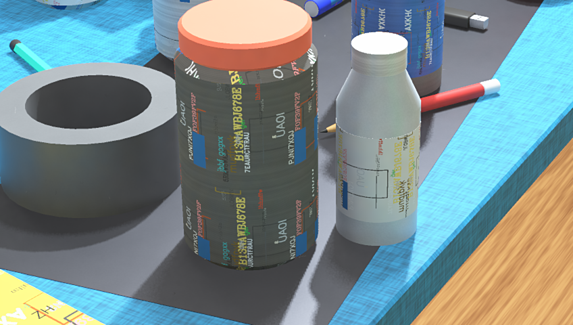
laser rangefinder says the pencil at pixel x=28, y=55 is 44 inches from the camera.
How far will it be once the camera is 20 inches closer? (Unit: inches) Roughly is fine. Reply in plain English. That would be 24 inches.
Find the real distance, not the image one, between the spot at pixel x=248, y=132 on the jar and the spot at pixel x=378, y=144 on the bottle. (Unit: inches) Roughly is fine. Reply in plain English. Straight line: 3 inches.
